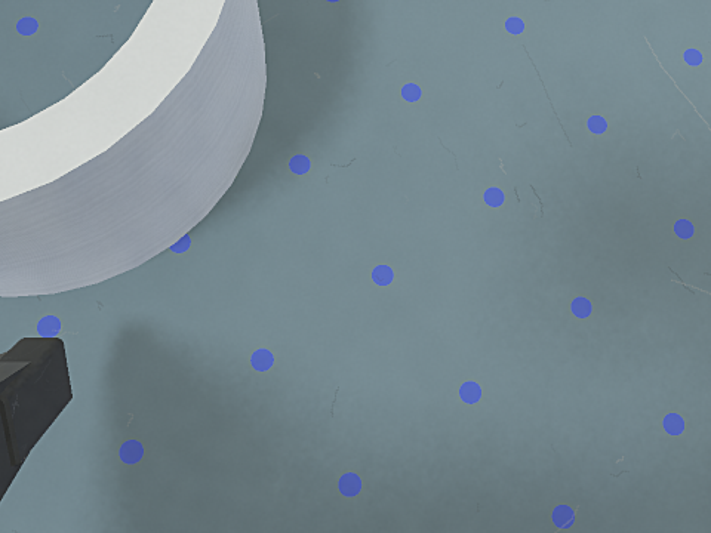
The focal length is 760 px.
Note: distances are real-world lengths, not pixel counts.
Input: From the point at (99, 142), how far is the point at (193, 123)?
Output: approx. 2 centimetres
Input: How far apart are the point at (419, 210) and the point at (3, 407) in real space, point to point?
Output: approx. 9 centimetres
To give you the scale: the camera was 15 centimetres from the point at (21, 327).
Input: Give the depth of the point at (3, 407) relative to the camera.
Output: approx. 11 centimetres
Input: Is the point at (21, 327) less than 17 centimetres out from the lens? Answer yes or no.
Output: yes
